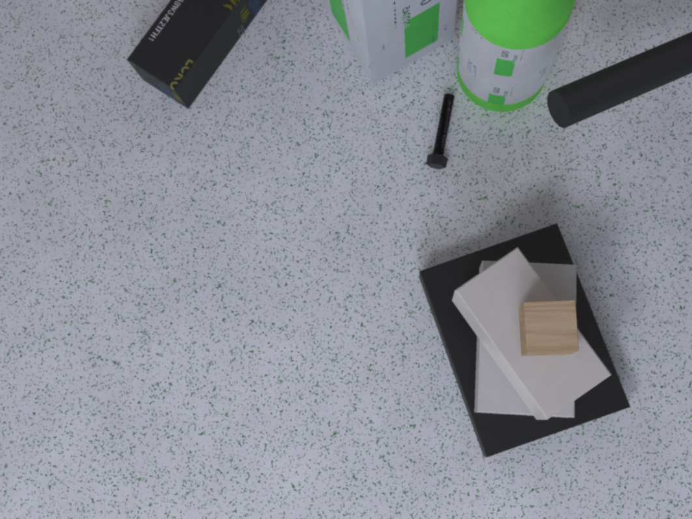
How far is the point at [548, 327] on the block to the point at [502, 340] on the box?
3.5 cm
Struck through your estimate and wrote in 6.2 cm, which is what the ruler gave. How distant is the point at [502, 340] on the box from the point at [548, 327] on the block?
6.2 cm
